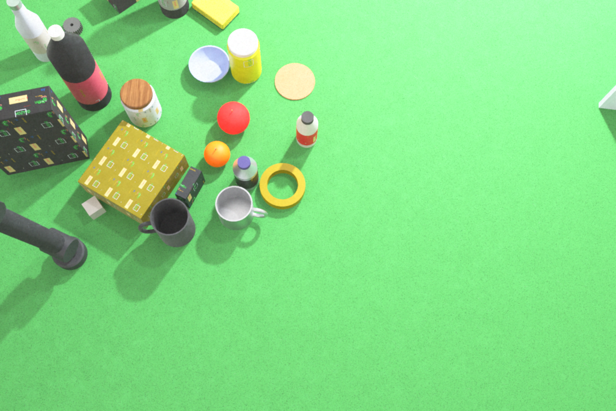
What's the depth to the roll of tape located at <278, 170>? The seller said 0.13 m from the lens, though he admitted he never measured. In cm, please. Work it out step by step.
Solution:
Real size ≈ 11.0 cm
Endpoints: (259, 186), (304, 186)
Size in pixels = 304 - 259 = 45 px
Focal length ≈ 700 px
Depth = focal length * real size / size in pixels = 700 * 11.0 / 45 = 171.1 cm
